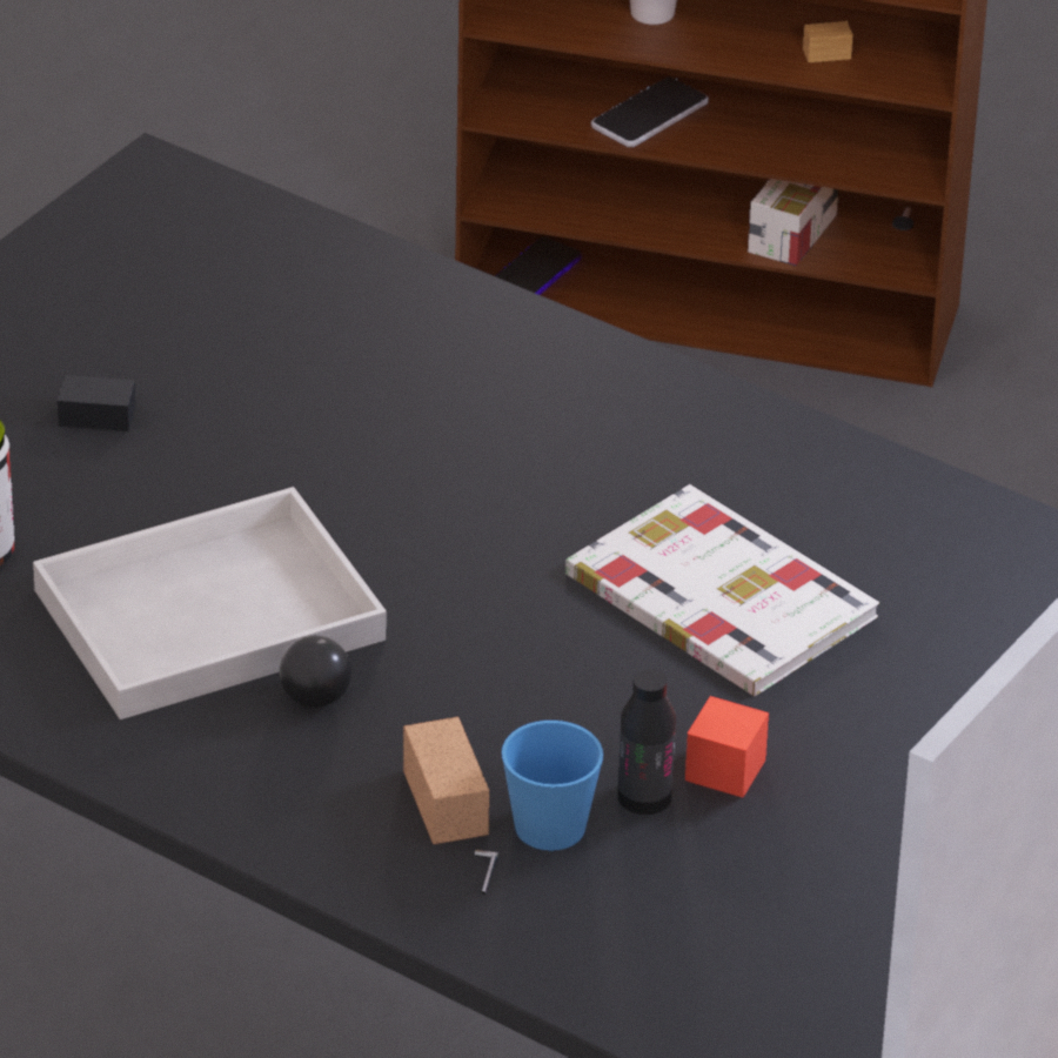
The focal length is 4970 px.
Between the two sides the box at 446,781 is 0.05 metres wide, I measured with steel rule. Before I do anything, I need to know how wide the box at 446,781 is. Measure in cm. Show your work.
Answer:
True size ≈ 5.0 cm (as stated)
No estimate is needed, so the answer is 5.0 cm.
